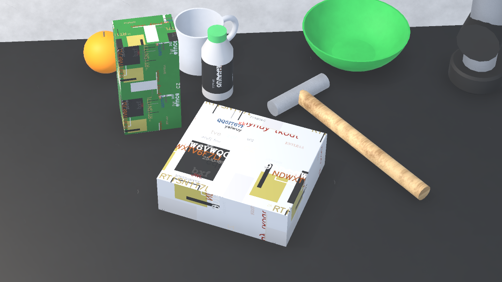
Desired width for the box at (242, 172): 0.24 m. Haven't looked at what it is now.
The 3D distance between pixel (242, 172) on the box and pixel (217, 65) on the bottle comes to 0.23 m.
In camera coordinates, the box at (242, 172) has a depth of 1.54 m.
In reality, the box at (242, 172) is 0.21 m wide.
